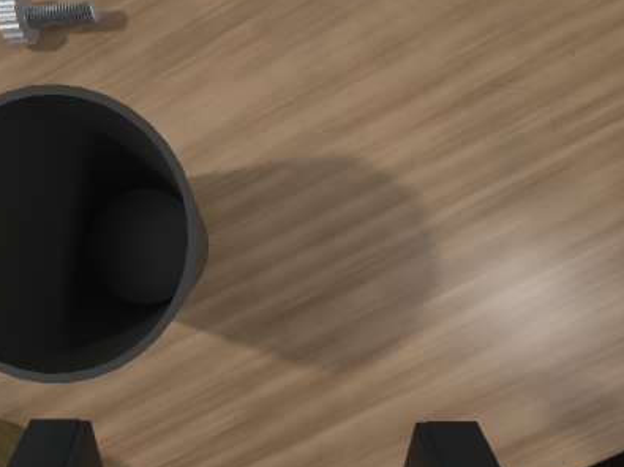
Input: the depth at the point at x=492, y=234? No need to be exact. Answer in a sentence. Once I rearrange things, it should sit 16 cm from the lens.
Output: I'd say 26 cm.
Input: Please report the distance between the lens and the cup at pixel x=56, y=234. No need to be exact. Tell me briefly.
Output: 22 cm from the camera.
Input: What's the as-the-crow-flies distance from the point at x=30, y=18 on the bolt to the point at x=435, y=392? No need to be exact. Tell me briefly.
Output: Estimated: 26 cm.
